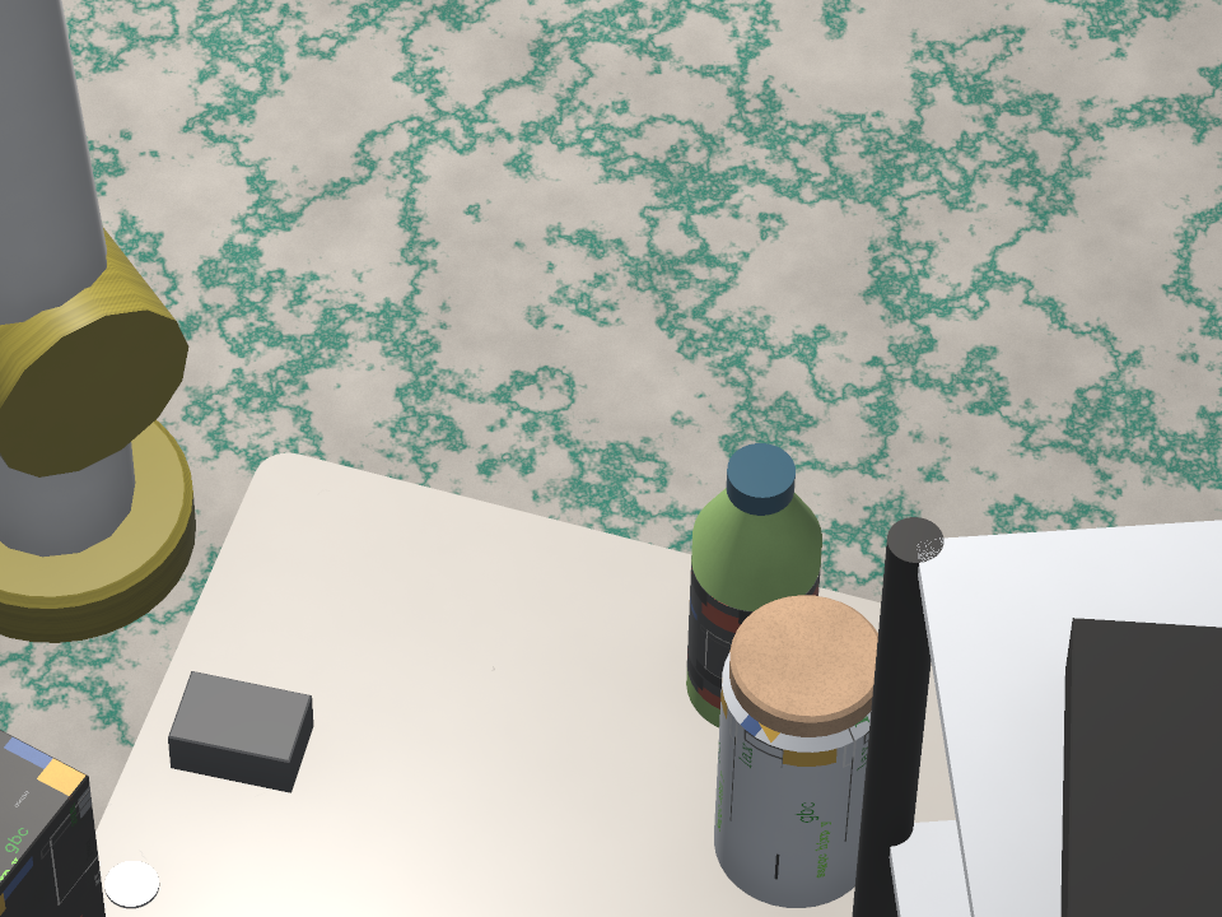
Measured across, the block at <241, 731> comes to 6 centimeters.
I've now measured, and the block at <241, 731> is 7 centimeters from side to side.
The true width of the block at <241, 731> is 7 centimeters.
